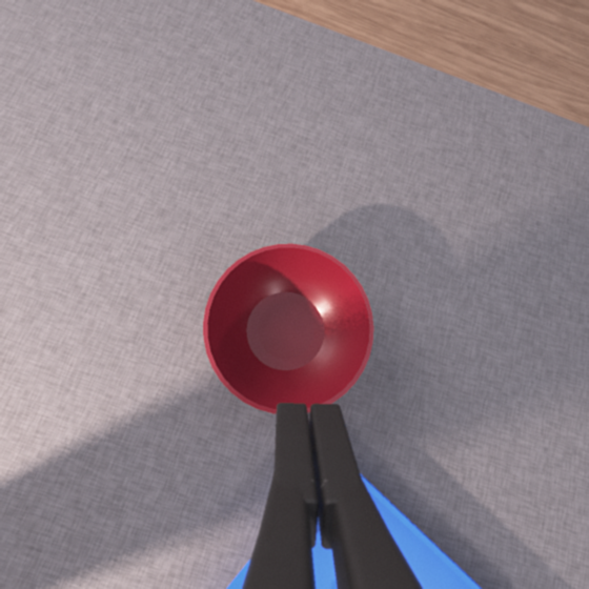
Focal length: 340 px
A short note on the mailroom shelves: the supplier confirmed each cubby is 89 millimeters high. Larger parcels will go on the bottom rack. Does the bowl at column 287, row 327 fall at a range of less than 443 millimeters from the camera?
Yes.
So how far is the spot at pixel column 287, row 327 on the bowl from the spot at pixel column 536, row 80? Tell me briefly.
About 1739 millimeters, straight-line.
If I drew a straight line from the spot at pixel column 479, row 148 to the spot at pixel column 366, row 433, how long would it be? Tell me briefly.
approx 294 millimeters
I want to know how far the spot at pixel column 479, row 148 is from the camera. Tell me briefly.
It's roughly 339 millimeters from the lens.
